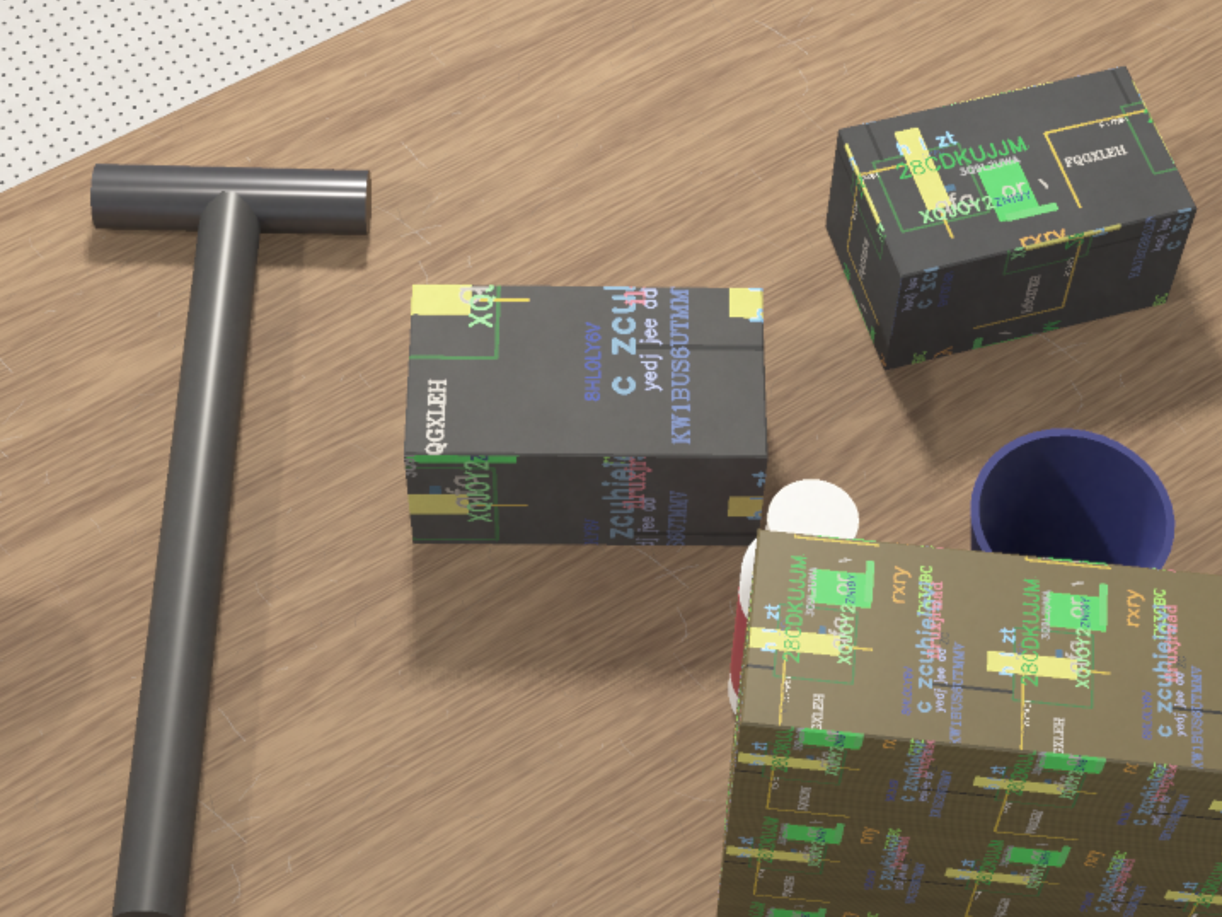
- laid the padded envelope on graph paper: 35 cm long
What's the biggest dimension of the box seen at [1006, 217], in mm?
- approx. 139 mm
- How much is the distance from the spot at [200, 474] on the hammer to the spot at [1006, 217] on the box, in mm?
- approx. 322 mm
